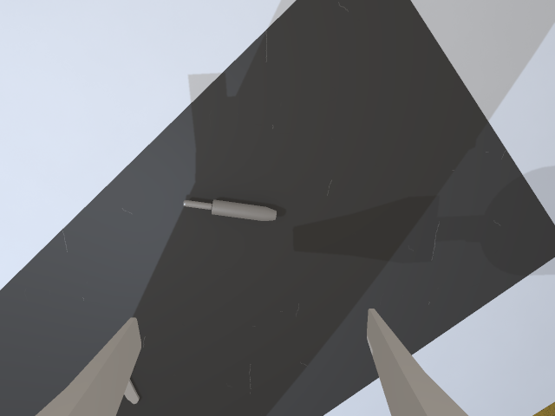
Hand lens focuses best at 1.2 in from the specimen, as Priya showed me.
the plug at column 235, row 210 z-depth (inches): 9.2
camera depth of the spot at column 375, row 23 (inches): 8.2
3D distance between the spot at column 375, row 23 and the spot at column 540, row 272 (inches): 8.5
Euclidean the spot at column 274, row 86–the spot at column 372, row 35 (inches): 2.4
